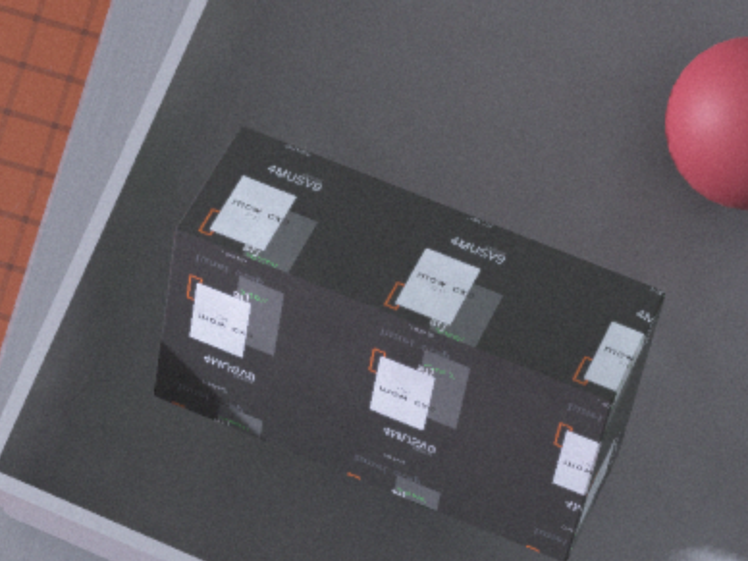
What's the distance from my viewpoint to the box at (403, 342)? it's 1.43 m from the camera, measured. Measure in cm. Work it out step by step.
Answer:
Depth = 143.0 cm (given)
So the depth is 143.0 cm.
